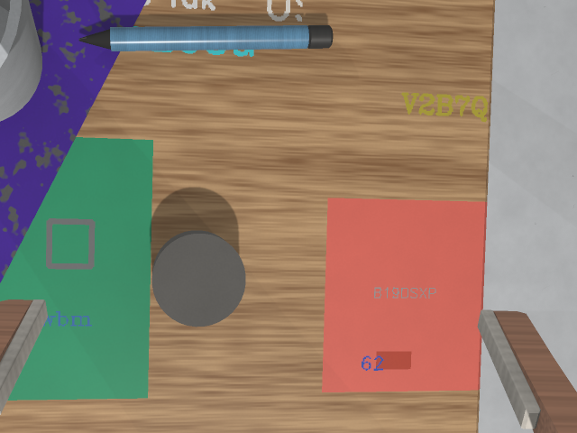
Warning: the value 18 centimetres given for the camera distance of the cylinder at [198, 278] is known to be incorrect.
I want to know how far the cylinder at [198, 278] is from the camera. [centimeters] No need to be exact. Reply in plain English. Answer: Relative to the camera, the cylinder at [198, 278] sits at a depth of 28 centimetres.
